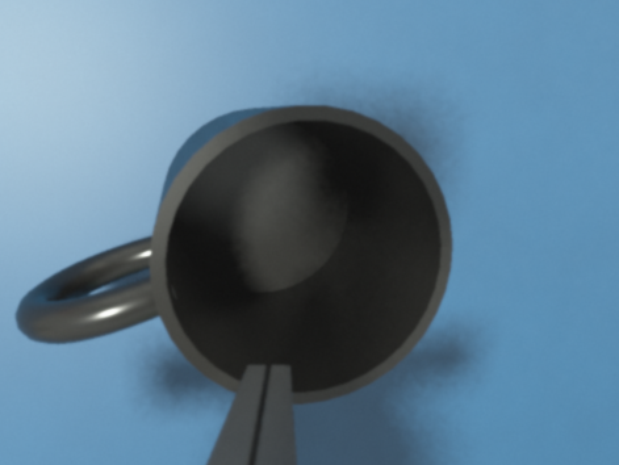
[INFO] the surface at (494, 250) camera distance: 219 millimetres
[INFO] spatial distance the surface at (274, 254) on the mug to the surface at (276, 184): 25 millimetres
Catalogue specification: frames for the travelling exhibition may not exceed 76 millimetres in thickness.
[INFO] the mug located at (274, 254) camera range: 194 millimetres
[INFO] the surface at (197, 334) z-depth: 126 millimetres
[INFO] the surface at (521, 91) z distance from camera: 207 millimetres
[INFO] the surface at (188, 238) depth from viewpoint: 186 millimetres
